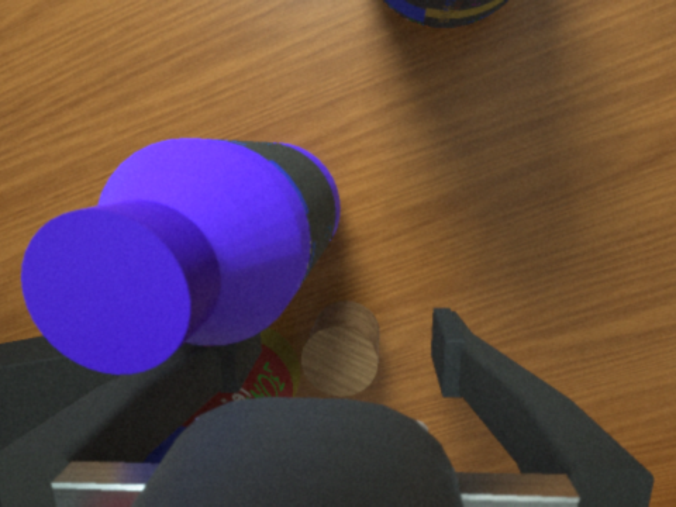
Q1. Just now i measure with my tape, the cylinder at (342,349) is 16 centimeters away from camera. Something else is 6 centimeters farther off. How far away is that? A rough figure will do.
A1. 22 centimeters.

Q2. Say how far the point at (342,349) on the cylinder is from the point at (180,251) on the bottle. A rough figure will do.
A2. 10 centimeters.

